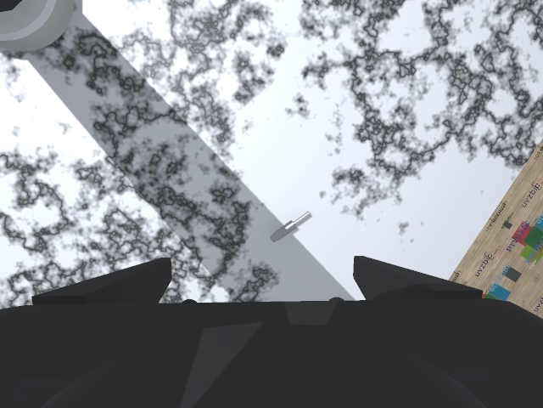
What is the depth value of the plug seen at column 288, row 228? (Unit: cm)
The camera is 23.3 centimetres from the plug seen at column 288, row 228.
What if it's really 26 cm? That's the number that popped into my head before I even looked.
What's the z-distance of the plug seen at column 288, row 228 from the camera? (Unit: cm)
Somewhere near 23.3 centimetres.
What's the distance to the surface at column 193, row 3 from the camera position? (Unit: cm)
21.1 centimetres from the camera.
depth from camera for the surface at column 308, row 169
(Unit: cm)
It's roughly 23.6 centimetres from the lens.
